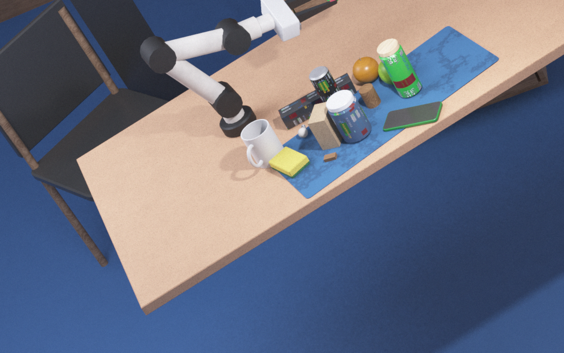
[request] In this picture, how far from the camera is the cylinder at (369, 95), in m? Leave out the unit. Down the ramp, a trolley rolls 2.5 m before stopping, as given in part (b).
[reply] 4.4
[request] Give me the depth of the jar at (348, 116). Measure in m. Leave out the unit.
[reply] 4.3
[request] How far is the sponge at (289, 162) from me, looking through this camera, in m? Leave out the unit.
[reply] 4.4
